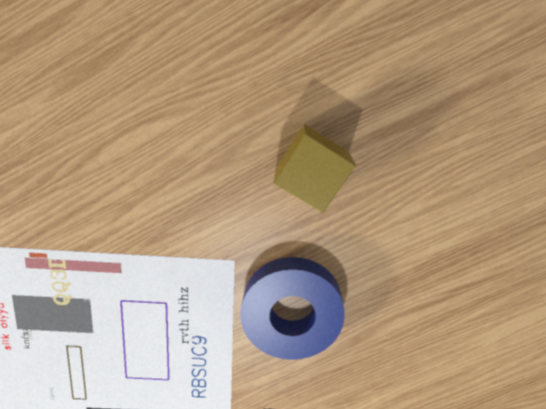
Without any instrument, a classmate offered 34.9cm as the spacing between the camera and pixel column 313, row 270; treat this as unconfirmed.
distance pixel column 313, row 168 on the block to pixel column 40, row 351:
25.4cm.
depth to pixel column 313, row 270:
29.3cm.
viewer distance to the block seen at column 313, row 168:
24.8cm.
